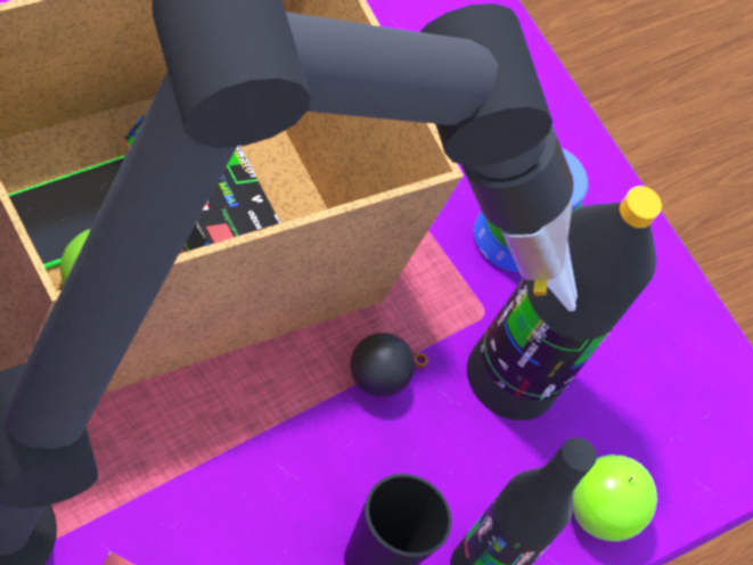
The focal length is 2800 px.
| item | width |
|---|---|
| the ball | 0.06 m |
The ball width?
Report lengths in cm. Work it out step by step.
True span ≈ 6.0 cm (as stated)
There's nothing to calculate: the width is 6.0 cm.
